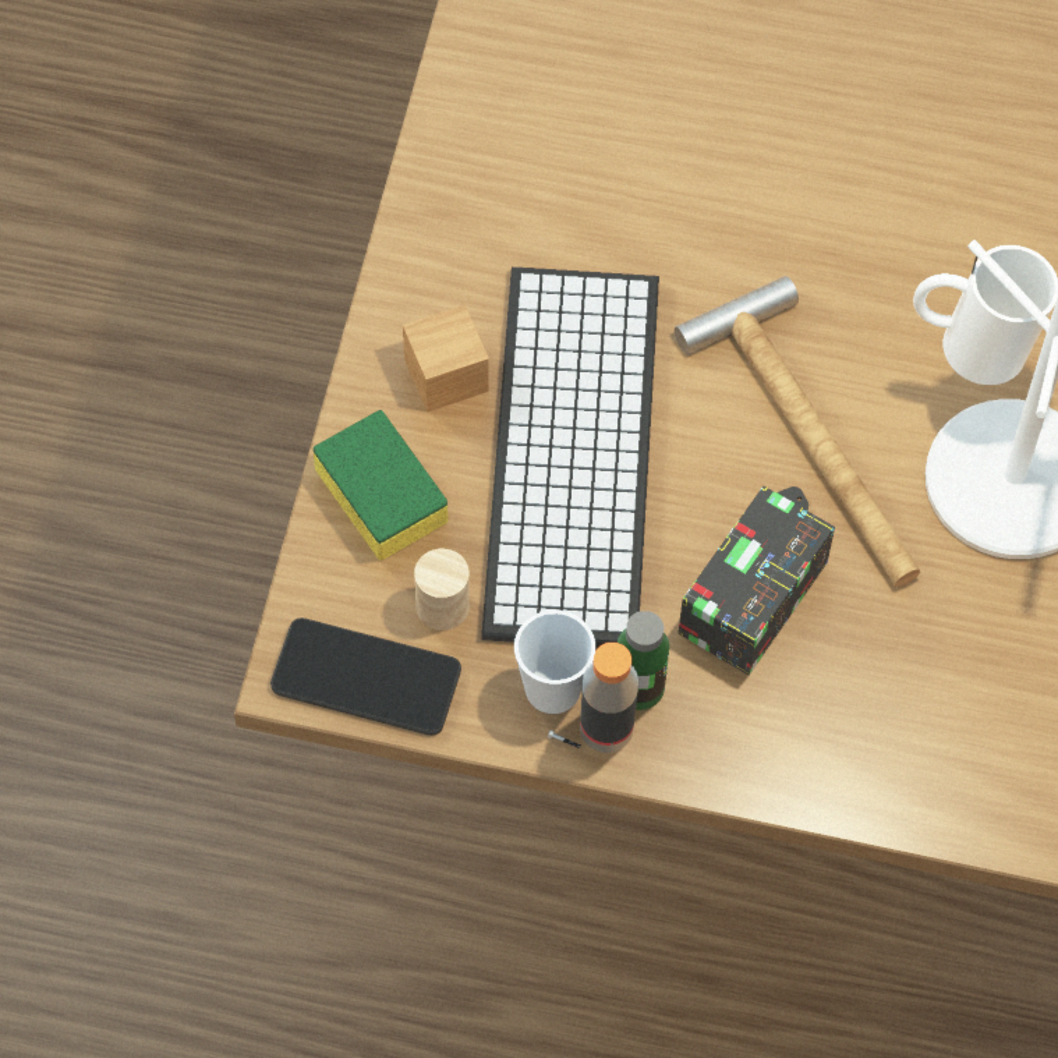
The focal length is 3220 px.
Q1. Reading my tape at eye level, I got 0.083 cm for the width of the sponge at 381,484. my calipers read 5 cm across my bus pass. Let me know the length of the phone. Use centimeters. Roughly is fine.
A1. Maybe 15 cm.

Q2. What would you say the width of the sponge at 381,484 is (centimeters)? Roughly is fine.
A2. About 8 cm, going by the photo. Is 0.083 cm a typo?

